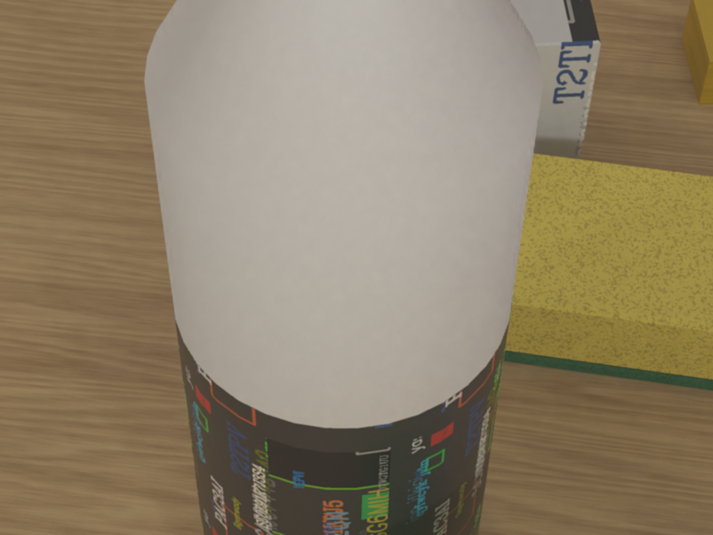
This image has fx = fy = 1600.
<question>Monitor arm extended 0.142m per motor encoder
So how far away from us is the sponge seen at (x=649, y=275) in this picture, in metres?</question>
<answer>approx. 0.568m</answer>
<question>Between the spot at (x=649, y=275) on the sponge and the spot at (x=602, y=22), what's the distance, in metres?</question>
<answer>approx. 0.175m</answer>
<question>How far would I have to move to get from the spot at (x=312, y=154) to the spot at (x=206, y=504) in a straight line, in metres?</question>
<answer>approx. 0.172m</answer>
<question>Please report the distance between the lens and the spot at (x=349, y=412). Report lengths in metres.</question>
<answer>approx. 0.383m</answer>
